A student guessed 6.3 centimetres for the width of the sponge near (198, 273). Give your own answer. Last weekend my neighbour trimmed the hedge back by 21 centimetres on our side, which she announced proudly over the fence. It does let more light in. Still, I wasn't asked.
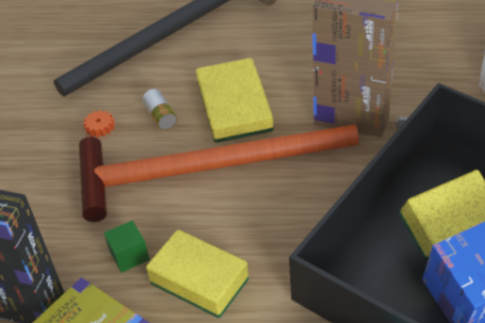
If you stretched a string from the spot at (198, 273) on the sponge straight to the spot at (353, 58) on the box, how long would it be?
My estimate is 29.6 centimetres.
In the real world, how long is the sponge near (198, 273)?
Around 9.4 centimetres, longest side.
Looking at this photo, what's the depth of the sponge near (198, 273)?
About 88.1 centimetres from the camera.
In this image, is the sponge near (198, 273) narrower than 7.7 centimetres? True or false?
true
